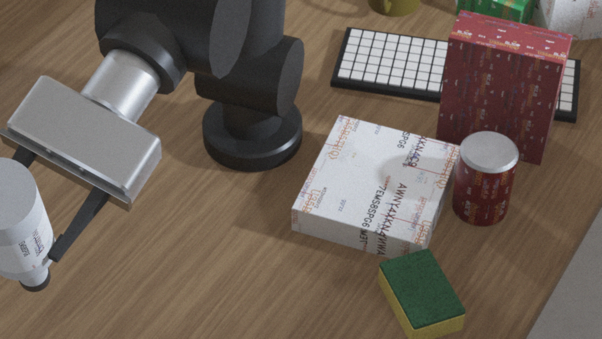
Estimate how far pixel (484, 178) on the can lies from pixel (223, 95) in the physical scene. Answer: ~354 millimeters
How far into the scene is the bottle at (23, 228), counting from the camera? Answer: ~868 millimeters
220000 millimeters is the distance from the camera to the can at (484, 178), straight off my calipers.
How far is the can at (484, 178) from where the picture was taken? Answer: That 220000 millimeters doesn't fit this picture. I'd estimate 1393 millimeters.
